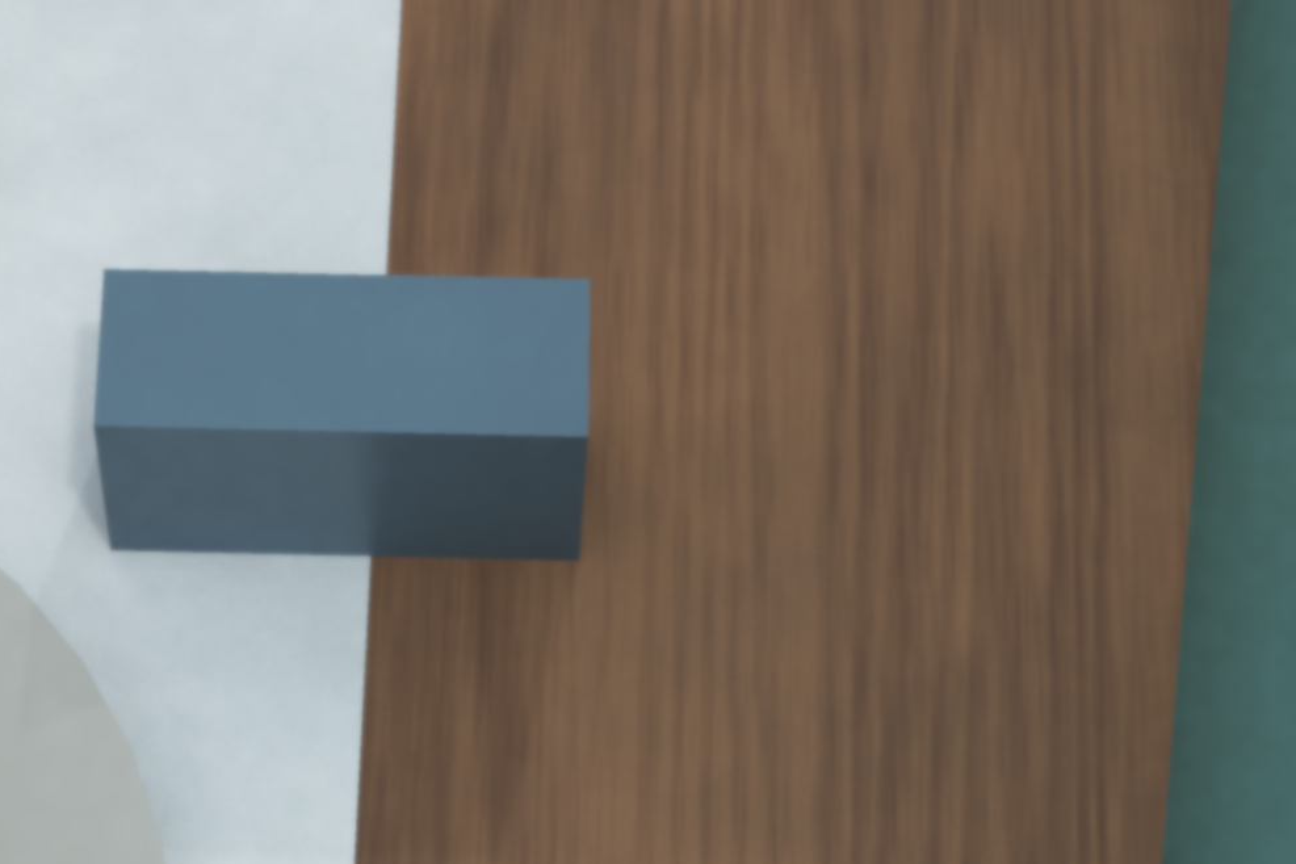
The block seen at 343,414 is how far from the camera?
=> About 31.3 inches.
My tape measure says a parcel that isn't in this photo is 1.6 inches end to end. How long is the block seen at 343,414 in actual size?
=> My estimate is 3.4 inches.
